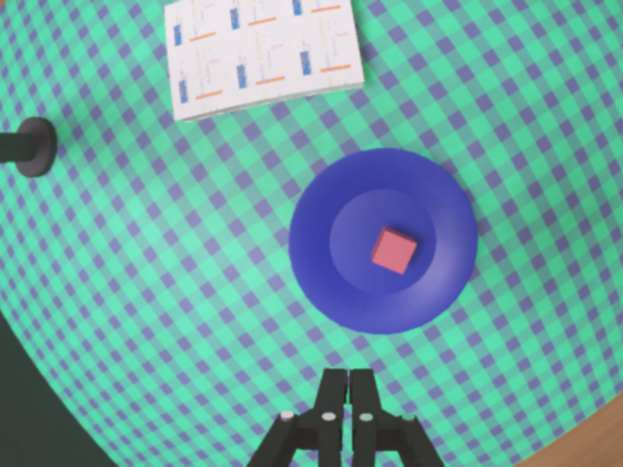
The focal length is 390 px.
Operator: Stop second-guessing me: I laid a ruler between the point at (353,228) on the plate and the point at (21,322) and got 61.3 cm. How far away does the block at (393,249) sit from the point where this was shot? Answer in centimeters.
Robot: 42.2
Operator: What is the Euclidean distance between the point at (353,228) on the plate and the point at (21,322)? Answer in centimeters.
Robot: 61.3
